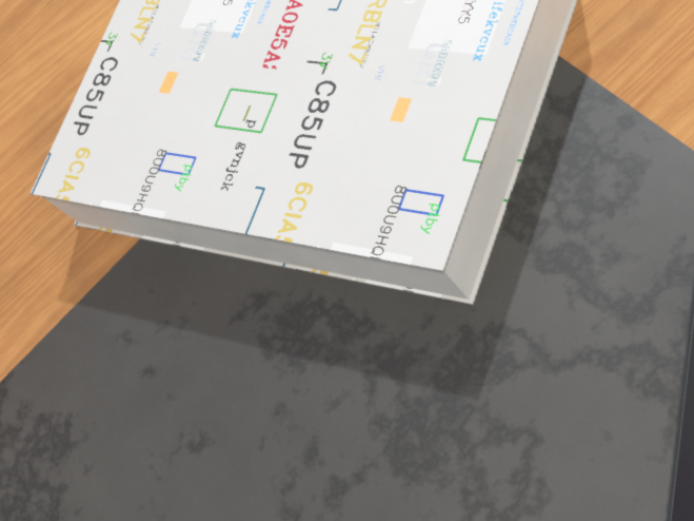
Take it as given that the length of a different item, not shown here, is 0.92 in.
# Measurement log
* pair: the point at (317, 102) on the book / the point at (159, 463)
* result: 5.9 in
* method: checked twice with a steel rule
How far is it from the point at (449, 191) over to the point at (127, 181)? 5.5 in.
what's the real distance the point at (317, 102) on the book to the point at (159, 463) 5.9 in.
